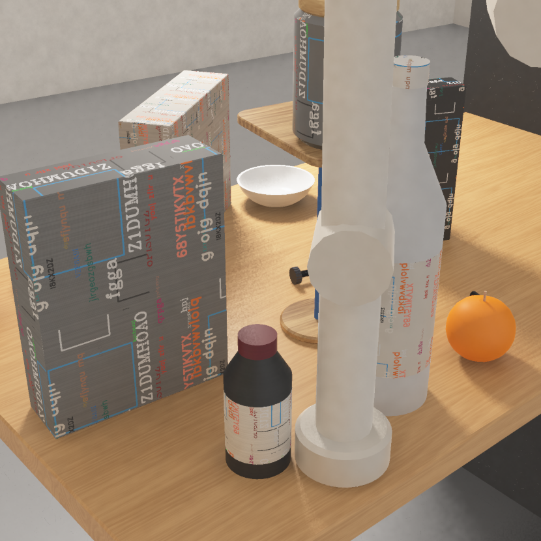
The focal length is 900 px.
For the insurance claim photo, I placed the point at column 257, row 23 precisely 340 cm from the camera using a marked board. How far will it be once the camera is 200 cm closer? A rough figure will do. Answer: 140 cm
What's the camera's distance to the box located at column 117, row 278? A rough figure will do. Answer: 56 cm
